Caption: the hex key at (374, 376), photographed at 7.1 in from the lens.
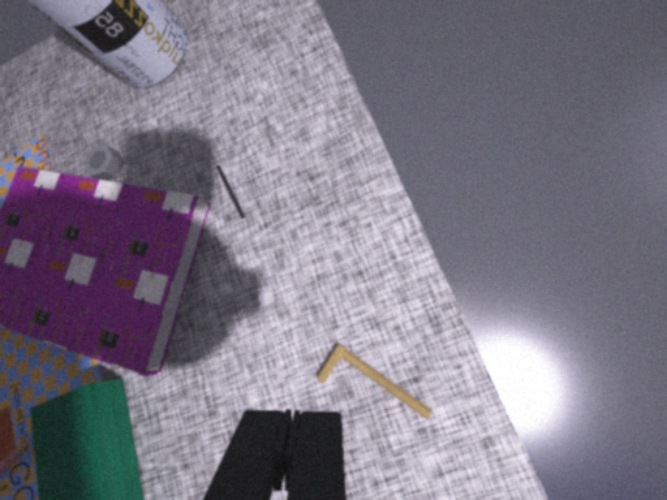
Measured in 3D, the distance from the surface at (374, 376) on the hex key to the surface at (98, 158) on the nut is 9 in.
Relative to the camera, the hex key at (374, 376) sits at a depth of 7.1 in.
